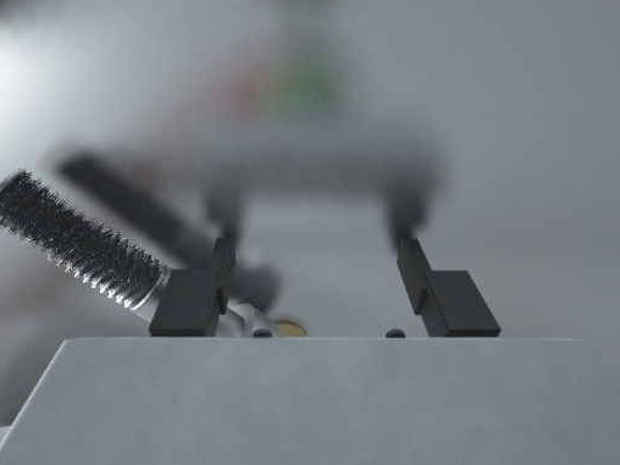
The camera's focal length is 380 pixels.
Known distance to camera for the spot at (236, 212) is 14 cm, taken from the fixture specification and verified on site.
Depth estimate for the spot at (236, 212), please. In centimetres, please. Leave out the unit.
14
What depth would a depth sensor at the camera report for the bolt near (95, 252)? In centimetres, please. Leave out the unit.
12.3
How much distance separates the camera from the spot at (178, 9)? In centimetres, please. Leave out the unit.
10
